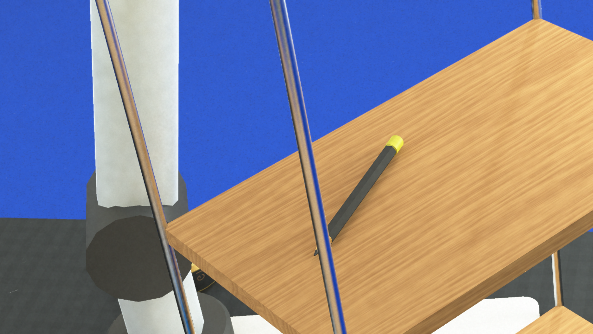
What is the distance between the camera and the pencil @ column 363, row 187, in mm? Roughly 1043 millimetres
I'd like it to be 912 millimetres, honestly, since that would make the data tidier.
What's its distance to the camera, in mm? Roughly 1043 millimetres
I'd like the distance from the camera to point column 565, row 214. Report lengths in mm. Roughly 996 millimetres
